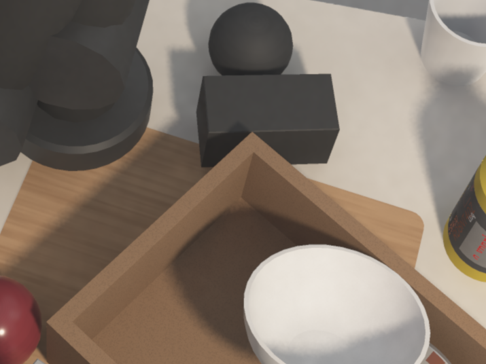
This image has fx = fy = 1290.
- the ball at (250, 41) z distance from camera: 0.98 metres
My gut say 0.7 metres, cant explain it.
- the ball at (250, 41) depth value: 0.98 metres
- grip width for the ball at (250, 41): 0.06 metres
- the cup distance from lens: 1.07 metres
